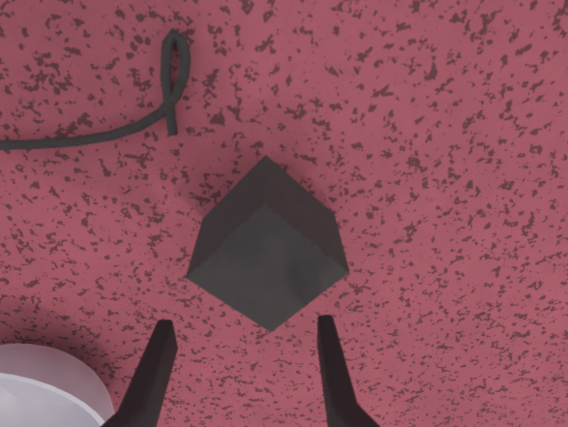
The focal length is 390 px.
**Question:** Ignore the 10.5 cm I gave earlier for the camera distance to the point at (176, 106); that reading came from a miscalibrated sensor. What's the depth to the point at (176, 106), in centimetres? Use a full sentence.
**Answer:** Along the camera's viewing axis, the point at (176, 106) is 12.9 cm out.

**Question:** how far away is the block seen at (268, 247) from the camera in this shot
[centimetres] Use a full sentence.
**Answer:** Relative to the camera, the block seen at (268, 247) sits at a depth of 11.5 cm.

